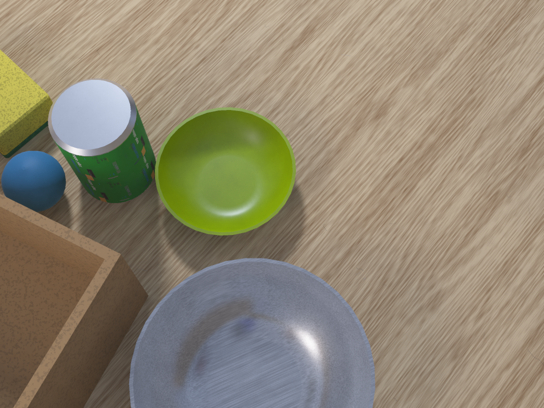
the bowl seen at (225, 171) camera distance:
697 mm
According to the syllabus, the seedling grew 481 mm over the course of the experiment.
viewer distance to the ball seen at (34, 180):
643 mm
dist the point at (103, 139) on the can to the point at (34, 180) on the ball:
94 mm
